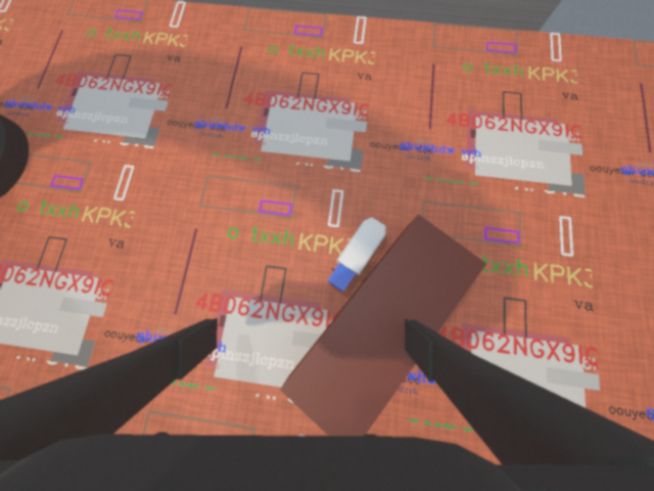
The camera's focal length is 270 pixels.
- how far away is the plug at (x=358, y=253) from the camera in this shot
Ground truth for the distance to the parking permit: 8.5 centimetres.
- 18.6 centimetres
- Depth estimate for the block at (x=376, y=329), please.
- 16.3 centimetres
